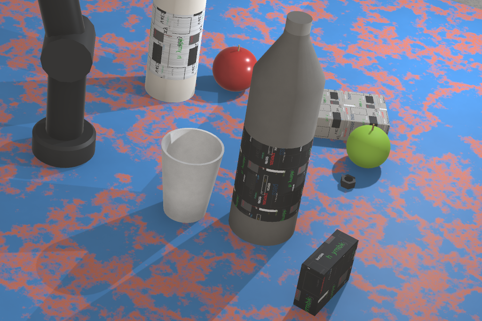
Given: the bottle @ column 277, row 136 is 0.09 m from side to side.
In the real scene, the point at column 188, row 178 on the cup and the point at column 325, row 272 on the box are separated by 0.23 m, point to point.
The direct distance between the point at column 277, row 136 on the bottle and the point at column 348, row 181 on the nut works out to 0.26 m.
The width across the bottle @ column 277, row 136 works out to 0.09 m.
